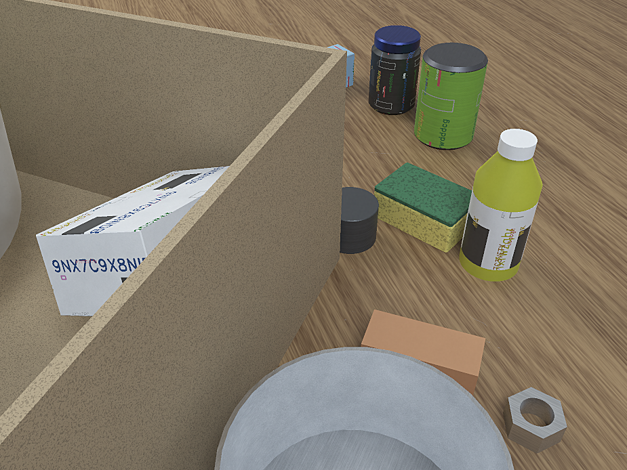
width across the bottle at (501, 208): 6 cm.
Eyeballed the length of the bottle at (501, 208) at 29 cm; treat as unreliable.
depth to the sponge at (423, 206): 63 cm.
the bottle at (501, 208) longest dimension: 15 cm.
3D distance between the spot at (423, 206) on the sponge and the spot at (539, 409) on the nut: 22 cm.
